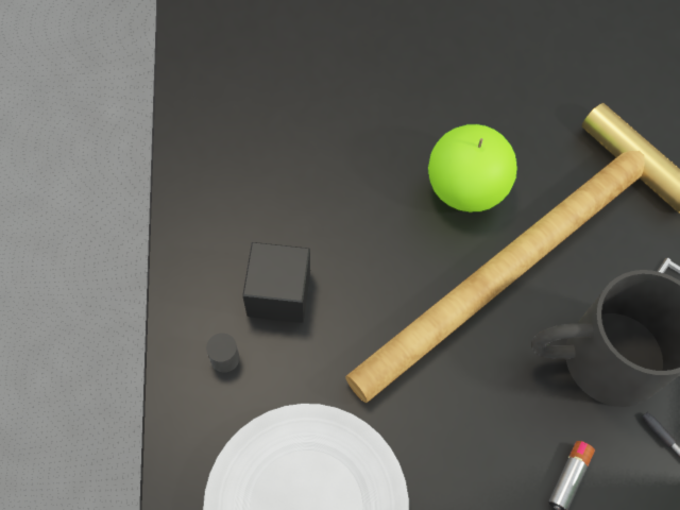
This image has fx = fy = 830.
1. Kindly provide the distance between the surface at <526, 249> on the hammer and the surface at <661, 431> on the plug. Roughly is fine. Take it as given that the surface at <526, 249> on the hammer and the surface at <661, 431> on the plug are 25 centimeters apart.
25 centimeters
